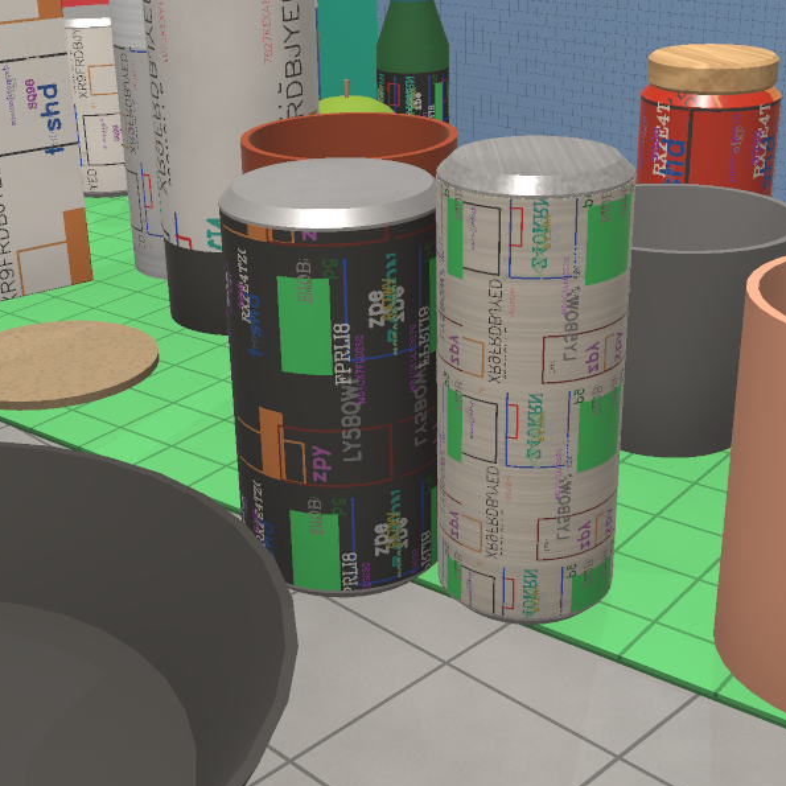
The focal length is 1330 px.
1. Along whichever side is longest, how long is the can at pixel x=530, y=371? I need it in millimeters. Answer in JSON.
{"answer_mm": 138}
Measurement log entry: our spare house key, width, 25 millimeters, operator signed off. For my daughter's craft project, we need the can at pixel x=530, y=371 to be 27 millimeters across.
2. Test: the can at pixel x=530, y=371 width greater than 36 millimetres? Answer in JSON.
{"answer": true}
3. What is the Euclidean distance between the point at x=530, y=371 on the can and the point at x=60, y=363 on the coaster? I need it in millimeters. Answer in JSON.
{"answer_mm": 283}
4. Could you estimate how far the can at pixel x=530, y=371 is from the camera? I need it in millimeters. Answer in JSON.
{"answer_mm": 352}
